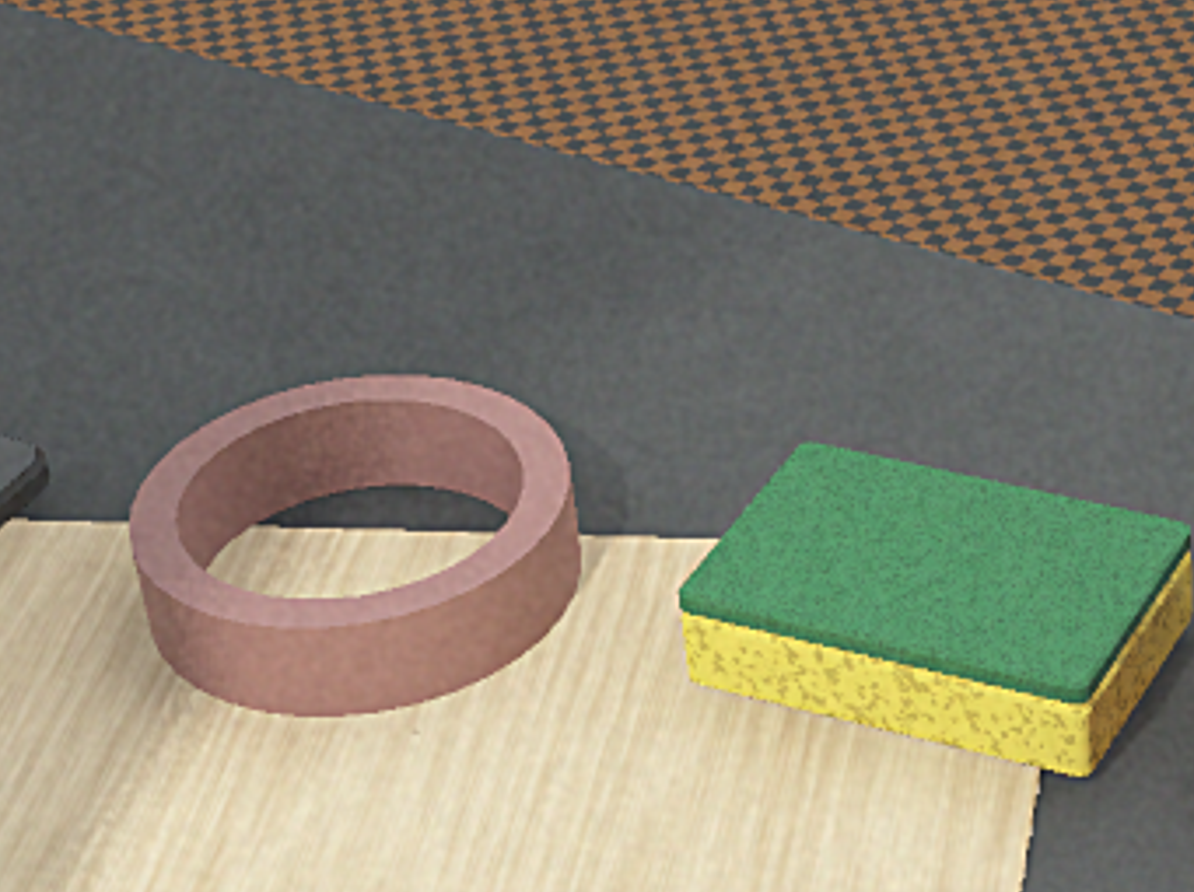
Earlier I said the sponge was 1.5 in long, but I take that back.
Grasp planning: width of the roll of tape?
3.7 in
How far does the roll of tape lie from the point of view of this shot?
30.2 in
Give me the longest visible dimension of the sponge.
3.9 in
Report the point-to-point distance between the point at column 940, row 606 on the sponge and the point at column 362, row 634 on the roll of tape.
4.8 in
